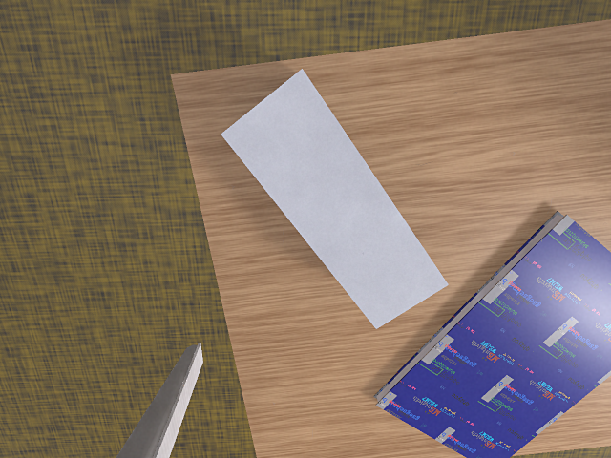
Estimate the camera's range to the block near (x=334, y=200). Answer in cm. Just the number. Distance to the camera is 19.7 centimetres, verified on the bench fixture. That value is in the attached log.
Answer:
19.7
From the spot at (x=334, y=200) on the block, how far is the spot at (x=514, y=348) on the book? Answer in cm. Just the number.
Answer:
20.6
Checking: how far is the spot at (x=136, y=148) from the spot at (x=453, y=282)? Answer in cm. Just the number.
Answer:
24.9
